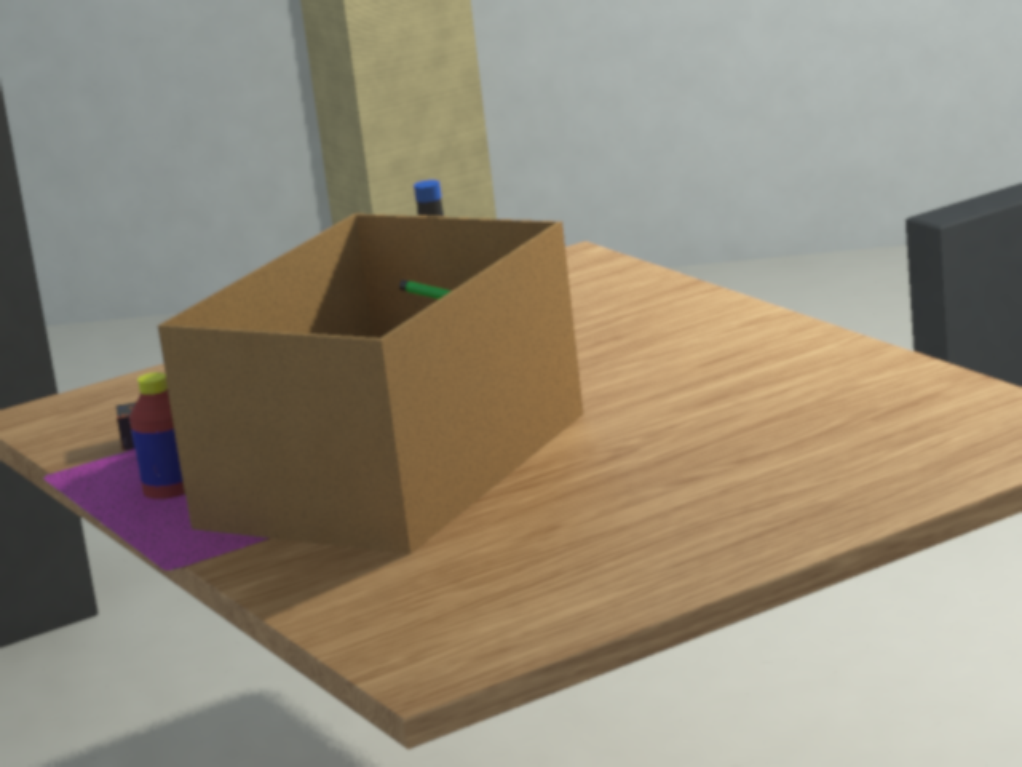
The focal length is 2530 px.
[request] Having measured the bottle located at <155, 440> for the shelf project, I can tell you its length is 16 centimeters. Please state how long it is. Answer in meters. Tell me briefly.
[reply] The span of the bottle located at <155, 440> along its longest direction is 0.16 metres.
